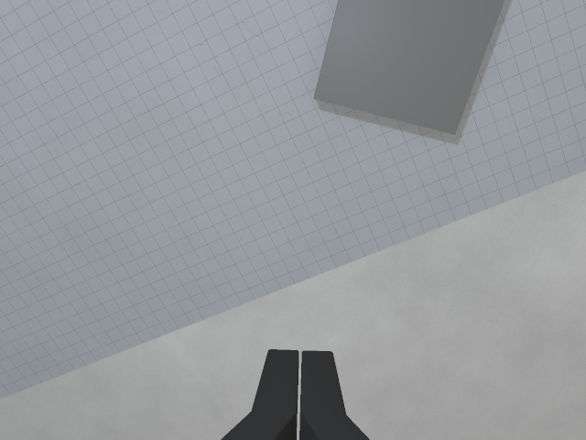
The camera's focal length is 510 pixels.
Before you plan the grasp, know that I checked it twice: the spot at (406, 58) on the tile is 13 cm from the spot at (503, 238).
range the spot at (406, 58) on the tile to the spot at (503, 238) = 13 cm
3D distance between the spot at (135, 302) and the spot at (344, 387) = 16.2 cm
